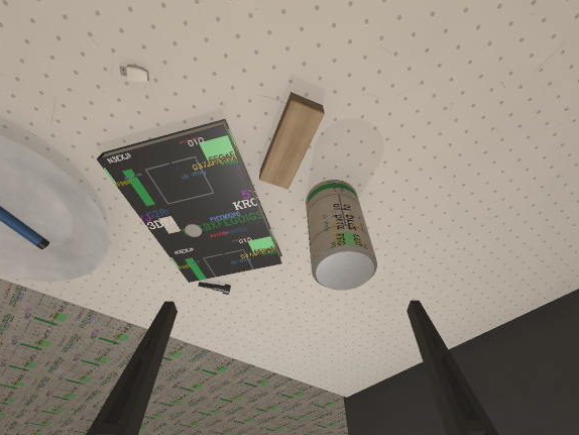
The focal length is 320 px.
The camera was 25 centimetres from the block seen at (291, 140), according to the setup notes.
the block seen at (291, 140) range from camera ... 25 centimetres
